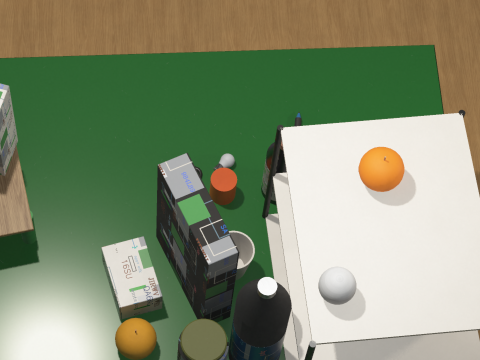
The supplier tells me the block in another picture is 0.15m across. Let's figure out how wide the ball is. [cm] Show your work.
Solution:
Depth ~ 224.2 cm
Edge pixels: (318, 285), (356, 285)
Size in pixels = 356 - 318 = 38 px
Focal length ~ 1520 px
Real size = depth * size in pixels / focal length = 224.2 * 38 / 1520 = 5.6 cm
